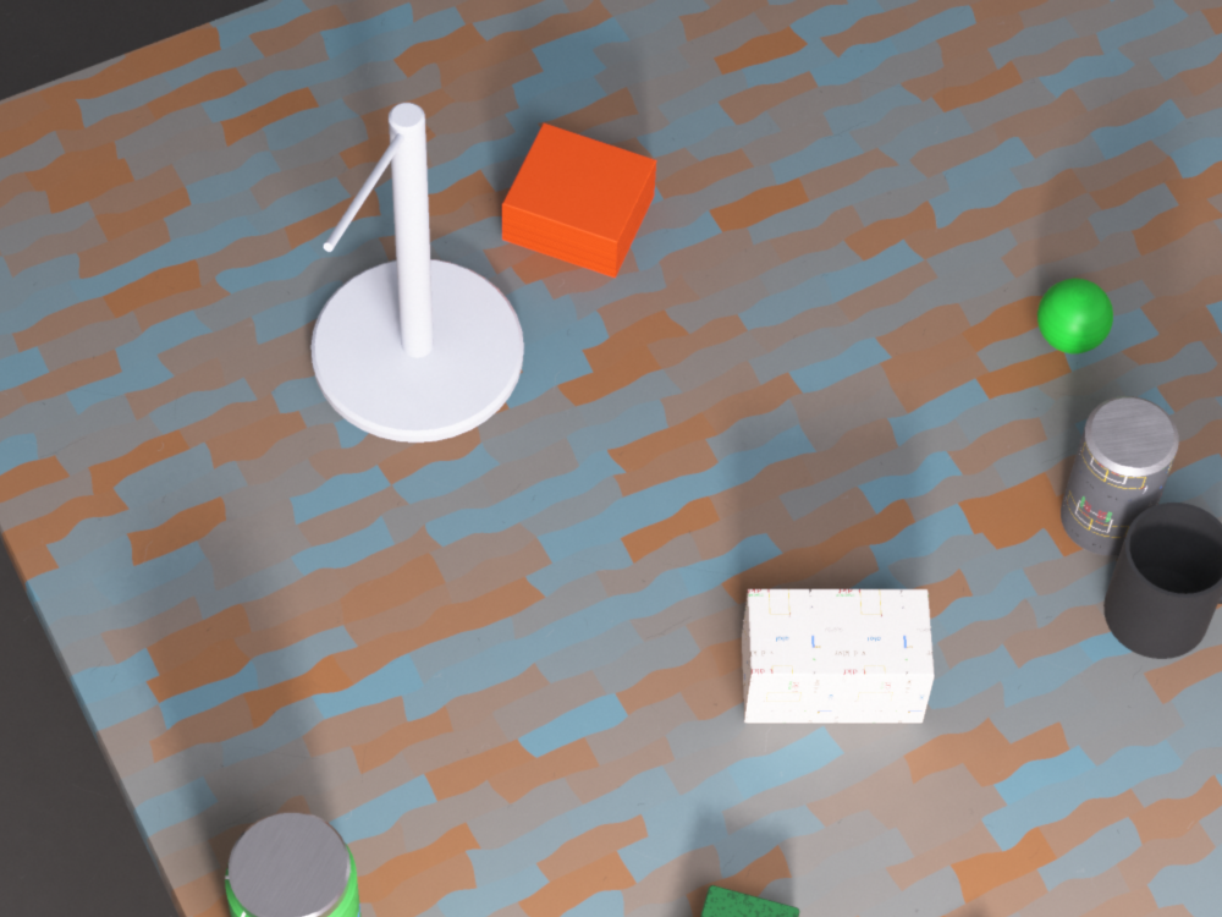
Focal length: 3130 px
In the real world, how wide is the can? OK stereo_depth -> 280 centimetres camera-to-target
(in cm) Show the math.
Distance from the camera = 280.0 cm (your figure)
Endpoints: (1074, 461), (1162, 490)
Size in the image = √((1162 − 1074)² + (490 − 461)²) = 93 px
Physical size = distance from the camera × size in the image / focal length = 280.0 × 93 / 3130 = 8.3 cm
